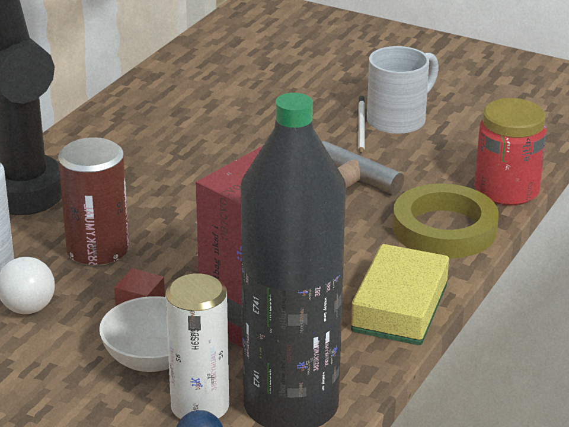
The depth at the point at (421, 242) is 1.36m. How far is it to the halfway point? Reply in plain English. That comes to 0.68m.
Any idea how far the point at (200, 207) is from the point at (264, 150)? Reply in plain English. It comes to 0.16m.
